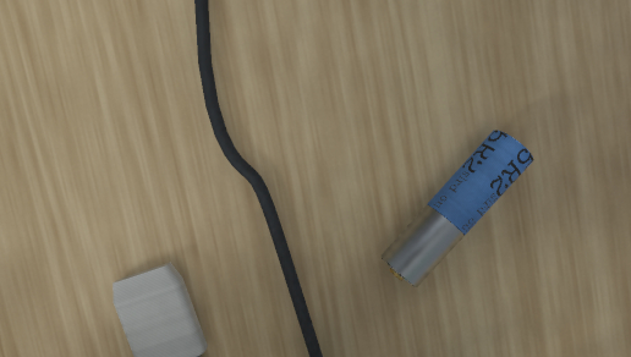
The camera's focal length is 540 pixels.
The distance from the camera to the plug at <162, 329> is 162 mm.
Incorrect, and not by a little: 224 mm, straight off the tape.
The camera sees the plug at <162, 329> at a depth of 224 mm.
